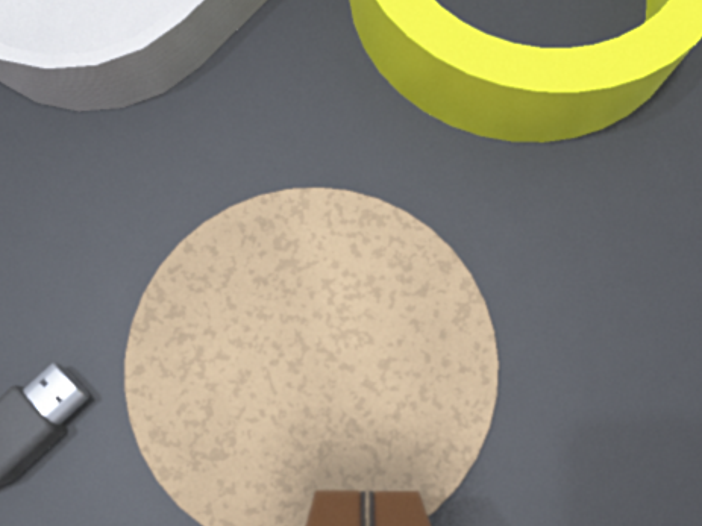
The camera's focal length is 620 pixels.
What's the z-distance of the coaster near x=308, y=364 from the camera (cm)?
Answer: 14.9 centimetres.
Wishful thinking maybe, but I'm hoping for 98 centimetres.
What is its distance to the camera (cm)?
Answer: 14.9 centimetres.
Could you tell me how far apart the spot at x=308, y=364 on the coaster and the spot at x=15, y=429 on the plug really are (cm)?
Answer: 6.7 centimetres.
